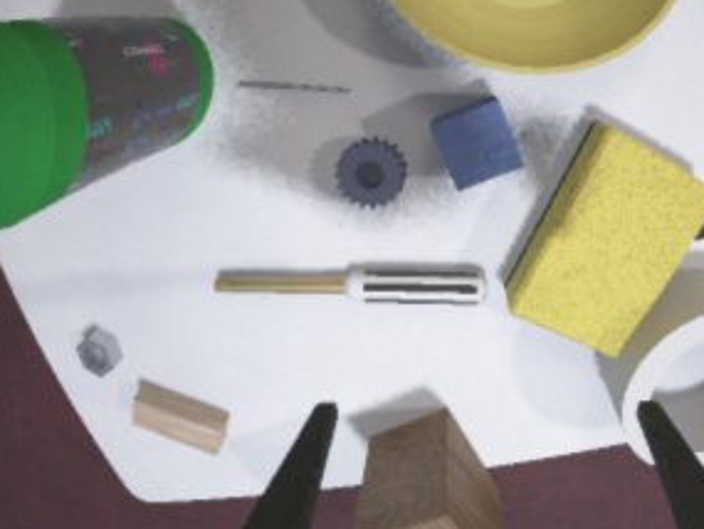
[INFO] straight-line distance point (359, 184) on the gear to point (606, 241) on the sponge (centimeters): 11.5
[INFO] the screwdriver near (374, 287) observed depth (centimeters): 26.2
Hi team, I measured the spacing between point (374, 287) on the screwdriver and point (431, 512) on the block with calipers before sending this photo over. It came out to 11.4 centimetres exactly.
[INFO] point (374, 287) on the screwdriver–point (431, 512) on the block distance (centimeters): 11.4
